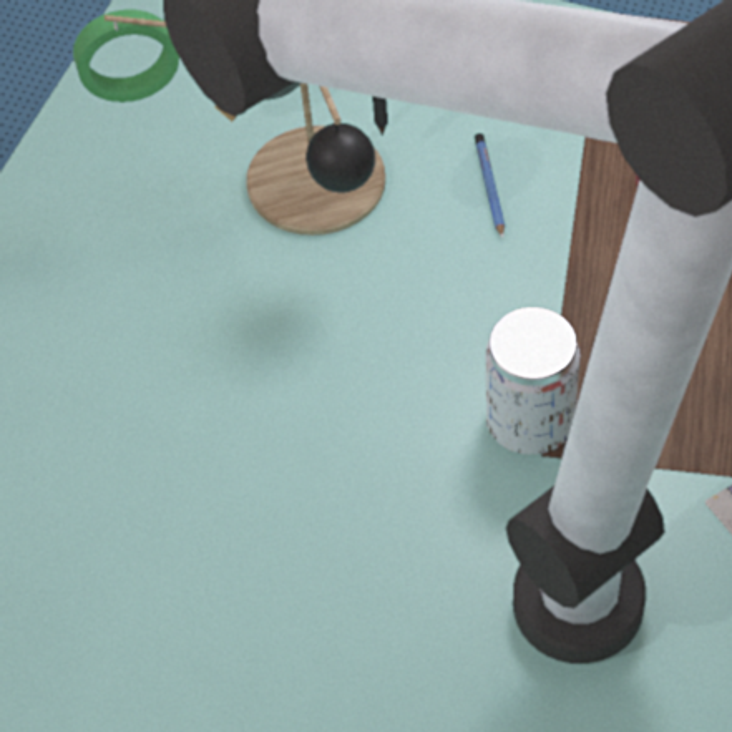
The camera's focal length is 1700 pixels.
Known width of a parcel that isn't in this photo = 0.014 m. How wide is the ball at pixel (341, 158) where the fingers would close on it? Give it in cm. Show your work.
Distance from the camera: about 163.5 cm
Edge pixels: (306, 157), (375, 157)
Size in pixels = 375 - 306 = 69 px
Physical size = distance from the camera * size in pixels / focal length = 163.5 * 69 / 1700 = 6.6 cm
